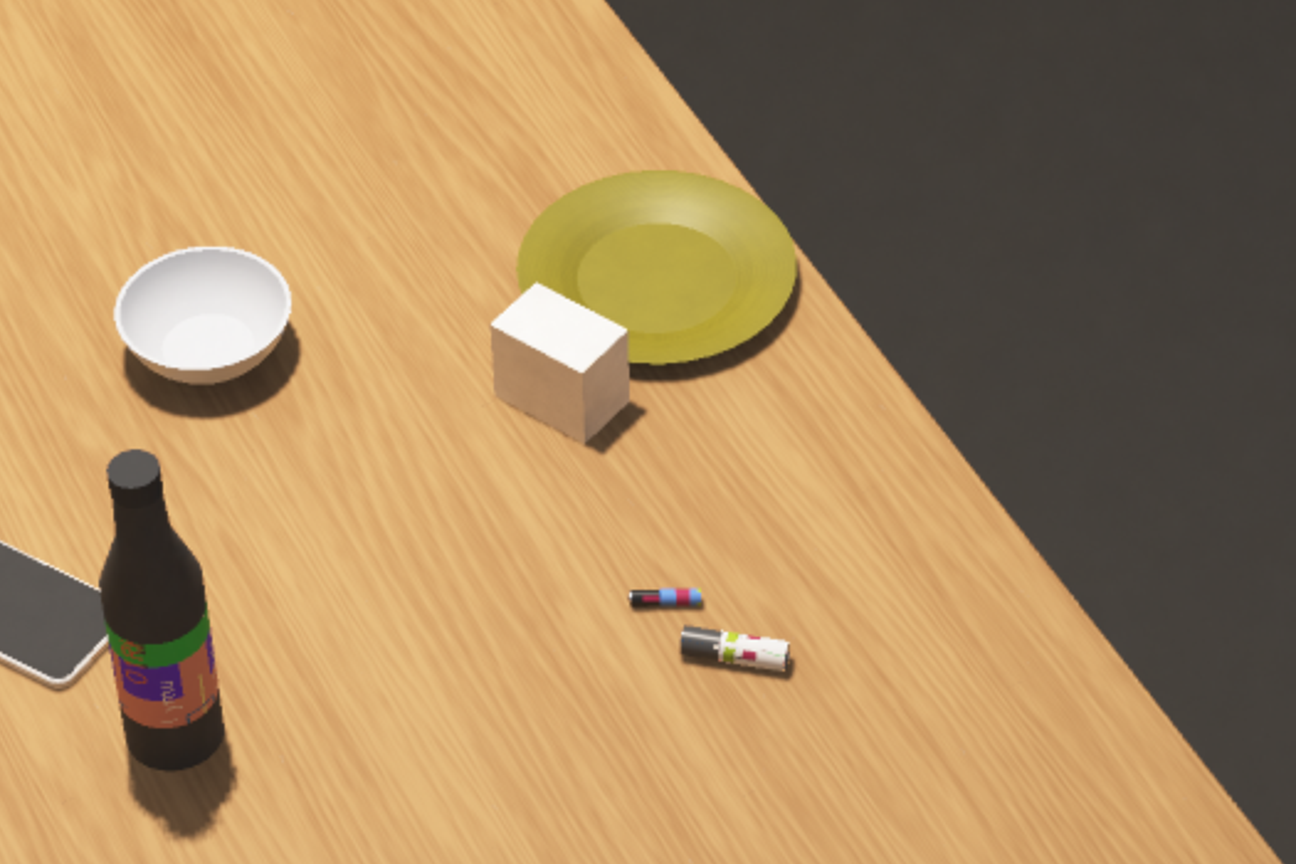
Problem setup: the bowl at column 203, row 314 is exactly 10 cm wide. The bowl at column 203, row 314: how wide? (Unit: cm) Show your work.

Physical size = 10.0 cm (your figure)
So the width is 10.0 cm.
